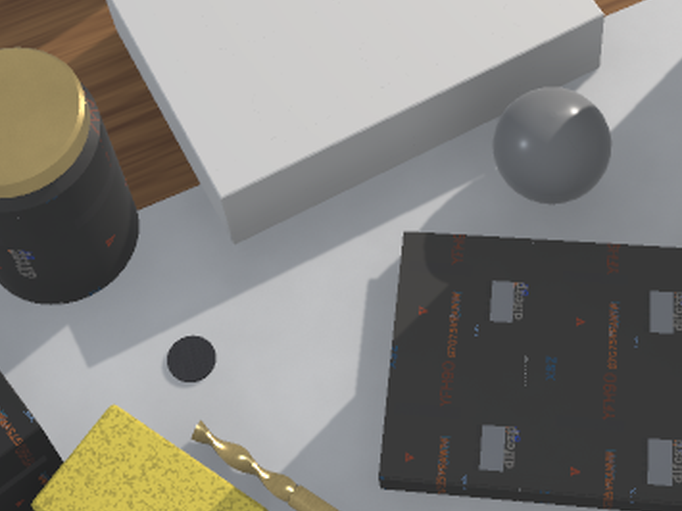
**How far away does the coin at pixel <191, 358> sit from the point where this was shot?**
79.1 centimeters, roughly.

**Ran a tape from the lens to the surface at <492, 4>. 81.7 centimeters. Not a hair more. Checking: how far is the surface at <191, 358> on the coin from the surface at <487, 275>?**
It comes to 14.7 centimeters.

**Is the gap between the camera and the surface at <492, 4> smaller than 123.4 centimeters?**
Yes.

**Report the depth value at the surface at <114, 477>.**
The camera is 73.5 centimeters from the surface at <114, 477>.

